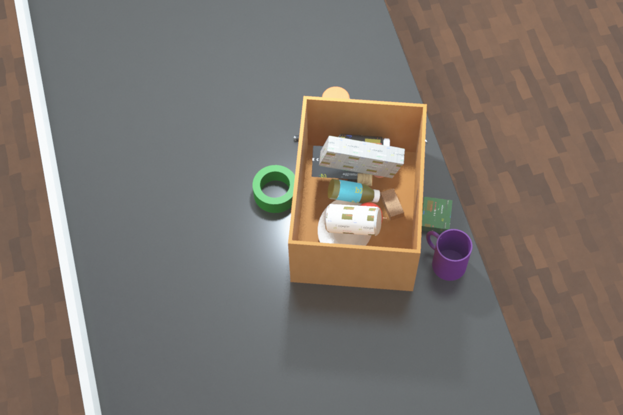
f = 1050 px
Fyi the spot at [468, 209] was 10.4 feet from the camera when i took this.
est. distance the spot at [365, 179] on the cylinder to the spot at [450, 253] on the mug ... 0.9 feet
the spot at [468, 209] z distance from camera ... 10.4 feet
